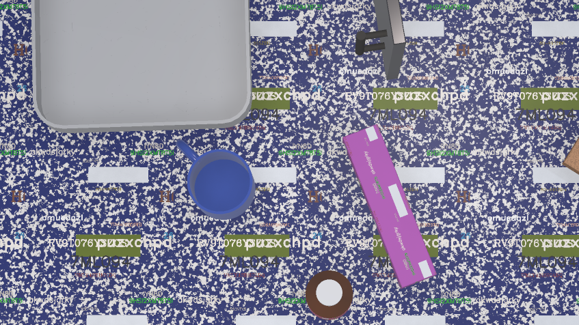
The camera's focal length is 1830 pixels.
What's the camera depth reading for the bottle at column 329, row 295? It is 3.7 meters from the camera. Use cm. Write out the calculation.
Distance = 370.0 cm (from the question)
So the depth is 370.0 cm.
